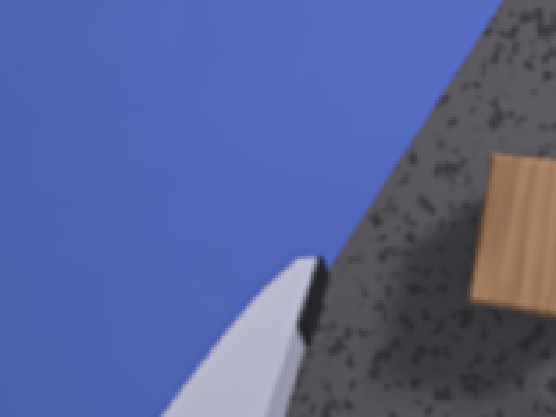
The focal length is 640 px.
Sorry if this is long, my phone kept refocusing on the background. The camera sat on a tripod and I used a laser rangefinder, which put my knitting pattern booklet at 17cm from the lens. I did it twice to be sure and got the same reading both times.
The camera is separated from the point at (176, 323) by 25.3cm.
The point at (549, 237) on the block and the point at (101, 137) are 18.6cm apart.
